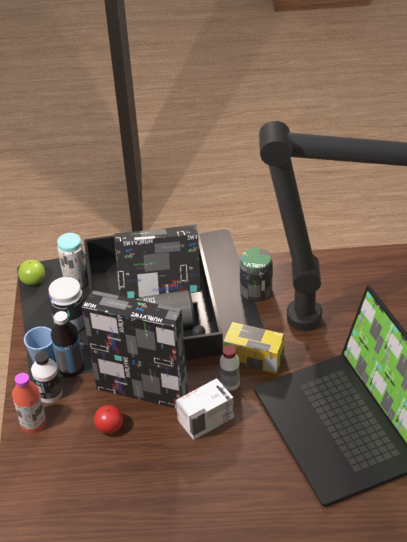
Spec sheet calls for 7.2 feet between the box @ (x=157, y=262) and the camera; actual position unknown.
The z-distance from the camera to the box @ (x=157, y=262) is 8 feet.
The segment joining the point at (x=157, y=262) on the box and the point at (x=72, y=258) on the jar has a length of 0.7 feet.
